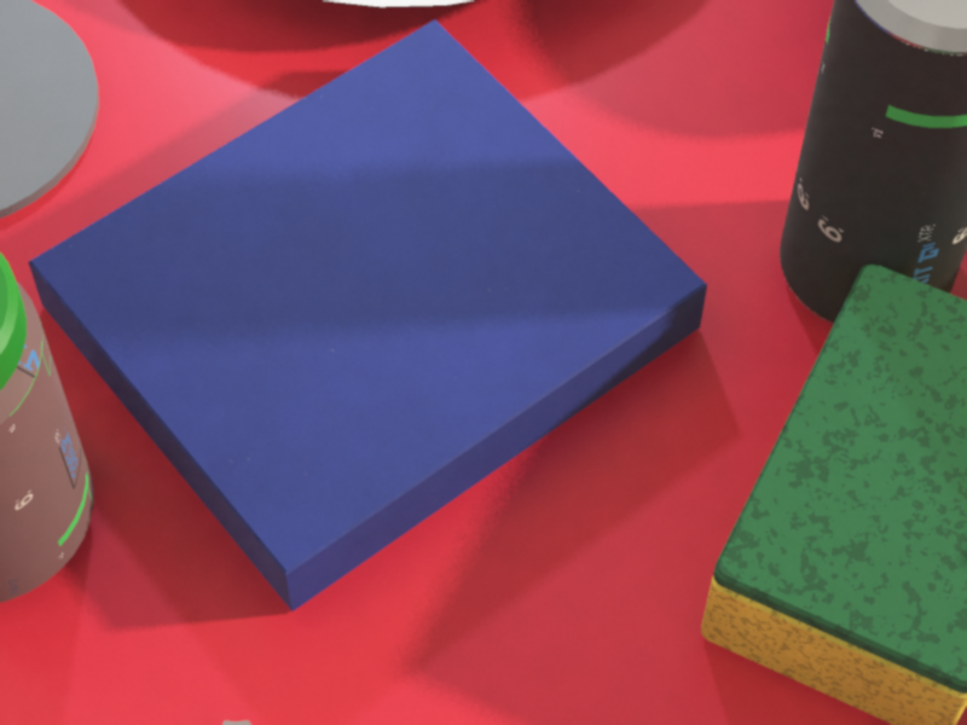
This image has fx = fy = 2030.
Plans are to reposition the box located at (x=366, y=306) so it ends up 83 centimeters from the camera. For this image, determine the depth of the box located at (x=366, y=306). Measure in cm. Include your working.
Real span ≈ 15.1 cm
Edge pixels: (153, 441), (570, 151)
Span in pixels = √((570 - 153)² + (441 - 151)²) = 508 px
Distance from the camera = focal length × real span / span in pixels = 2030 × 15.1 / 508 = 60.3 cm
